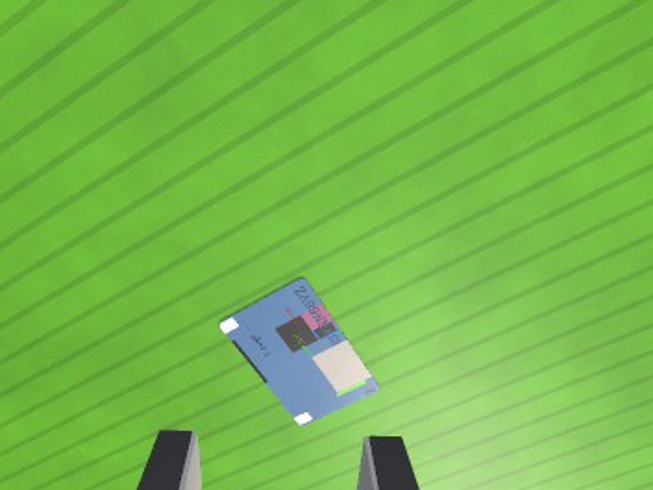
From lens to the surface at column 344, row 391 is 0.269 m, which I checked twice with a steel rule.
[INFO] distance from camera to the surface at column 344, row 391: 0.269 m
